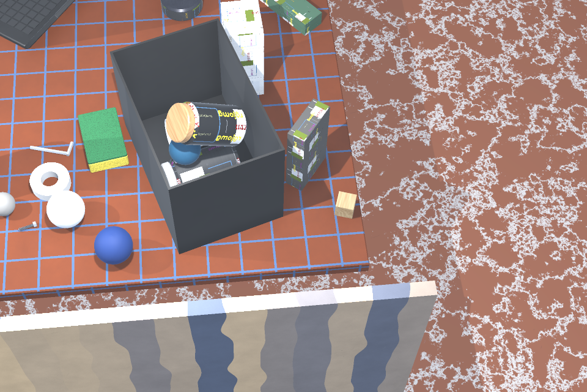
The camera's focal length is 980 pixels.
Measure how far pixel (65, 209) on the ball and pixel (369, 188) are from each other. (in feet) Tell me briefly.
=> 3.5 feet
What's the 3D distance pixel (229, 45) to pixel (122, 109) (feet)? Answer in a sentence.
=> That's roughly 0.9 feet.
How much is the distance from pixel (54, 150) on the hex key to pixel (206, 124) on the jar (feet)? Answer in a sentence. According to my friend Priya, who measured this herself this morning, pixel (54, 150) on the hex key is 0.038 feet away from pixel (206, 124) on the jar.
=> 0.038 feet can't be right. It looks like about 1.1 feet.
